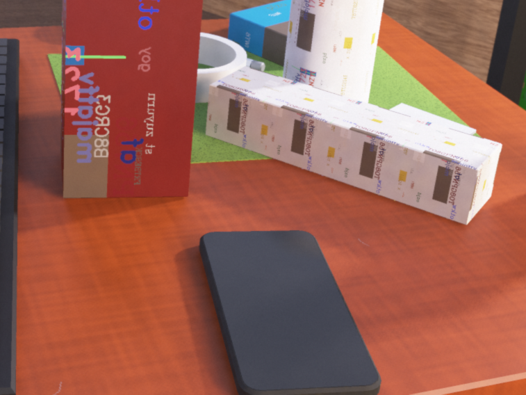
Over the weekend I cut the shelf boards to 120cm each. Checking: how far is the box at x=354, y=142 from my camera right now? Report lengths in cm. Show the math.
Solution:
Real span ≈ 19.9 cm
Edges: (208, 100), (492, 187)
Span in the image = √((492 - 208)² + (187 - 100)²) = 297 px
Focal length ≈ 1010 px
Distance from the camera = focal length · real span / span in the image = 1010 · 19.9 / 297 = 67.7 cm
